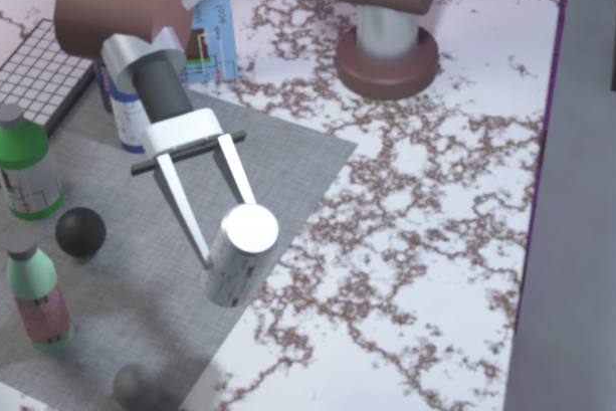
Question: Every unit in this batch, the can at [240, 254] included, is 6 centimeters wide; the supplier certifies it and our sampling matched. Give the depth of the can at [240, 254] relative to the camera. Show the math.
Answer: Real size ≈ 6.0 cm (as stated)
Endpoints: (214, 242), (264, 268)
Apparent size = √((264 - 214)² + (268 - 242)²) = 56 px
Focal length ≈ 1130 px
Depth = focal length × real size / apparent size = 1130 × 6.0 / 56 = 121.1 cm
